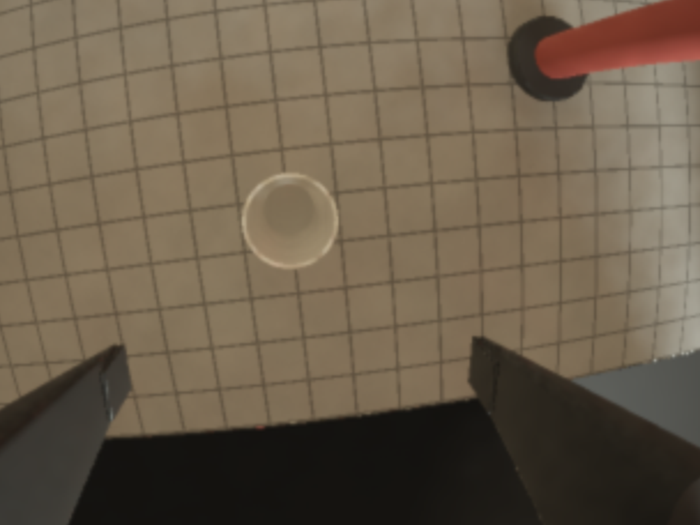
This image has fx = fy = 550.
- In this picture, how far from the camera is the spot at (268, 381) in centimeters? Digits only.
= 56.7
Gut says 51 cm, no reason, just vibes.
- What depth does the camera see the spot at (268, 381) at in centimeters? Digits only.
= 56.7
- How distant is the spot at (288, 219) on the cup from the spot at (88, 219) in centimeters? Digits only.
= 20.4
